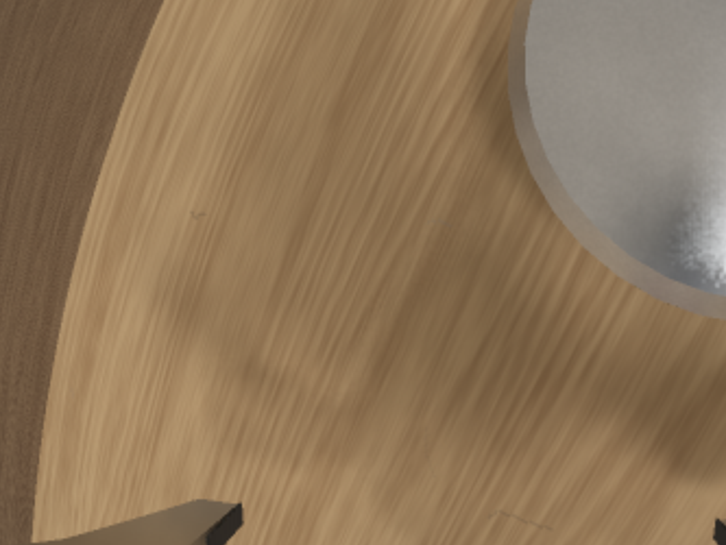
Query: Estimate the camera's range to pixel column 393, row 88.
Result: approx. 6 in
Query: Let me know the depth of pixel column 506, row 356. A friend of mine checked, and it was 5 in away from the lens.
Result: 5 in
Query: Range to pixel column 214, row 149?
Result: approx. 6 in
